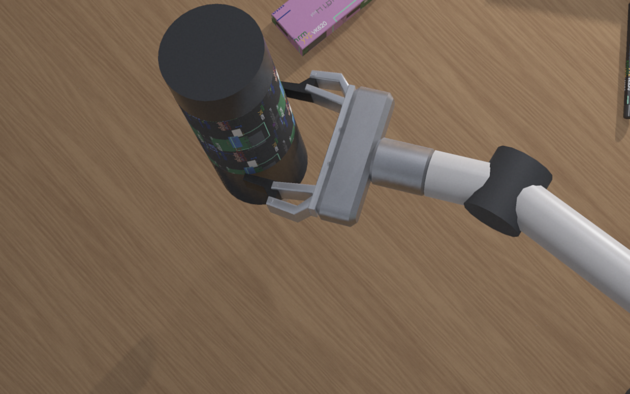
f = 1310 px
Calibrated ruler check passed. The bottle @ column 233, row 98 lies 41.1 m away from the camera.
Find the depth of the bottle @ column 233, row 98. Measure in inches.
Roughly 41.1 inches. The 41.1 m figure must have the wrong number or unit.
